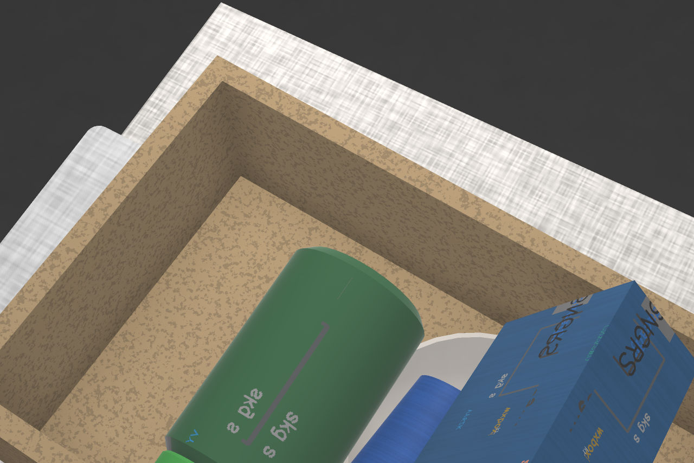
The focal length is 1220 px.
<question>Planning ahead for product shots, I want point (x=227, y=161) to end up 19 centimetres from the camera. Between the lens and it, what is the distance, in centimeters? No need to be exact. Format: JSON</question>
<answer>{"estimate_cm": 81}</answer>
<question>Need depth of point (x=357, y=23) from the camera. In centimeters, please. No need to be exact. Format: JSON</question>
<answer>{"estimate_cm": 204}</answer>
